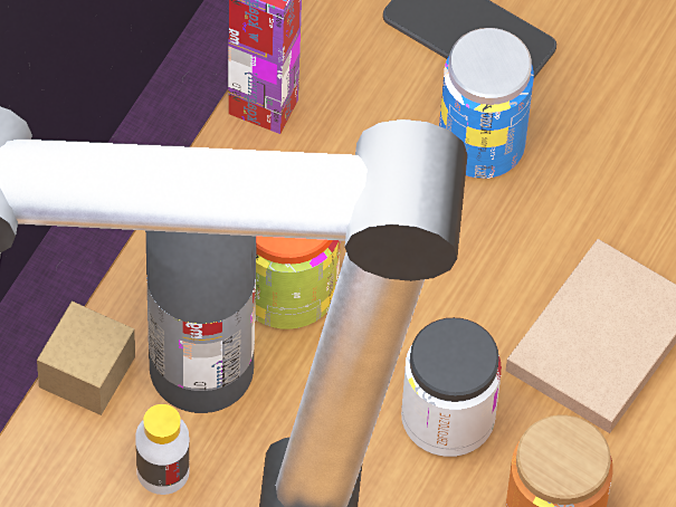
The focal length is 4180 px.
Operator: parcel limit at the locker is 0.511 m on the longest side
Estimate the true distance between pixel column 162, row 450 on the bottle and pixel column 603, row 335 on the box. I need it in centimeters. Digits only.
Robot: 39
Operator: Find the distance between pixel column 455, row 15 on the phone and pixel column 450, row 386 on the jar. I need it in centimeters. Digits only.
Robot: 44
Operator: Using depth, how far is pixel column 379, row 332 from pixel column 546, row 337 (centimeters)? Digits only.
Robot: 57
